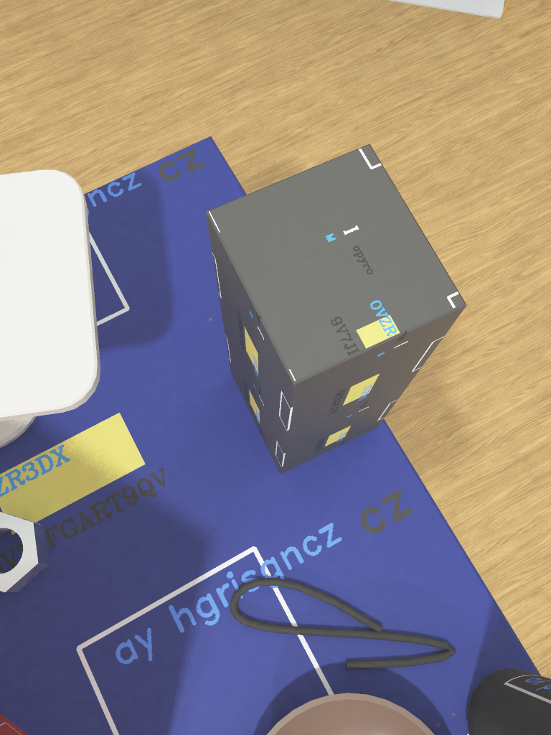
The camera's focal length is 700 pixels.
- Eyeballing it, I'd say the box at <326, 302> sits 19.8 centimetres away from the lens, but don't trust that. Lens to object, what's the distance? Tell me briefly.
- 23.5 centimetres or so.
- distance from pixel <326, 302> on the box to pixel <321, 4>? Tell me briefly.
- Straight line: 169.5 centimetres.
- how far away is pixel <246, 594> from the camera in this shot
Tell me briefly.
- 39.5 centimetres, roughly.
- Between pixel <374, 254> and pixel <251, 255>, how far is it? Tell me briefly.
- 4.3 centimetres or so.
